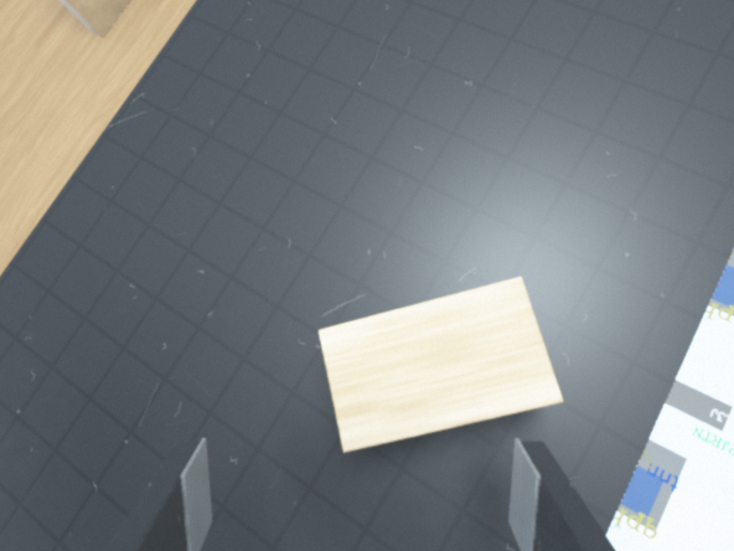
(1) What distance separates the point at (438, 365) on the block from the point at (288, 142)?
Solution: 113 millimeters
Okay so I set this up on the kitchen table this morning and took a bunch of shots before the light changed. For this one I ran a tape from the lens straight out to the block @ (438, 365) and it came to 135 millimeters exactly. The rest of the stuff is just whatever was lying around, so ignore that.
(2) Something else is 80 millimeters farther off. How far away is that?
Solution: 215 millimeters
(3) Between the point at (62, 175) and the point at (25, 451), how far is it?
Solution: 1402 millimeters
